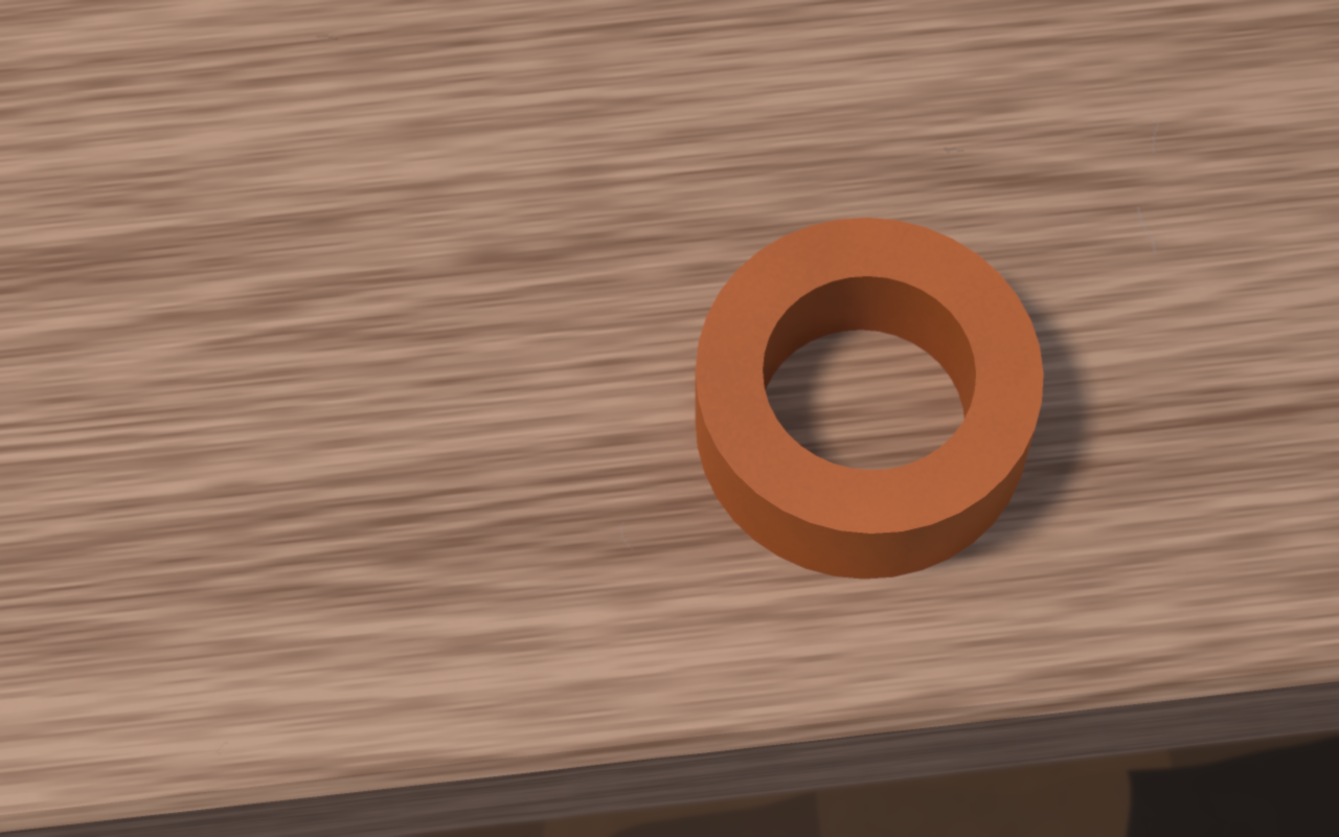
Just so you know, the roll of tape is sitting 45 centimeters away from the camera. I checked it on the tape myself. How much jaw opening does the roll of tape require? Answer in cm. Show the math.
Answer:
Depth ~ 45.0 cm, as given
Edges: (697, 354), (1030, 441)
Span in the image = sqrt((1030 - 697)**2 + (441 - 354)**2) = 344 px
Focal length ~ 2840 px
Real span = depth * span in the image / focal length = 45.0 * 344 / 2840 = 5.5 cm
